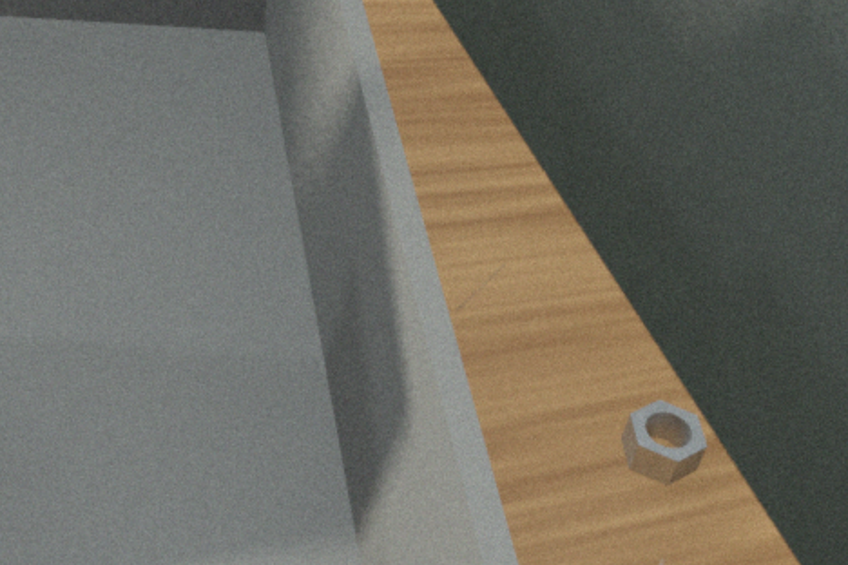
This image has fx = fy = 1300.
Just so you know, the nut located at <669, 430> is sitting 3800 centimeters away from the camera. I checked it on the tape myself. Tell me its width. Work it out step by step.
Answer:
3800 centimeters can't be right, so I'll go by the picture.
Distance from the camera ≈ 28.5 cm
Endpoints: (625, 426), (700, 458)
Span in pixels = sqrt((700 - 625)^2 + (458 - 426)^2) = 82 px
Real span = distance from the camera * span in pixels / focal length = 28.5 * 82 / 1300 = 1.8 cm
